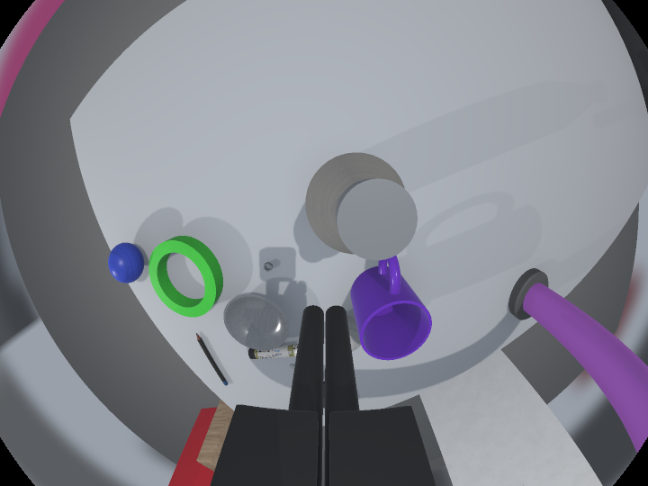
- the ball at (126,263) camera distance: 22.6 centimeters.
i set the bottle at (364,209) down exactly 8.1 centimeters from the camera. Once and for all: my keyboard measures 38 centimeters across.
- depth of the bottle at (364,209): 8.1 centimeters.
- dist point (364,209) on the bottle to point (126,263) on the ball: 30.6 centimeters.
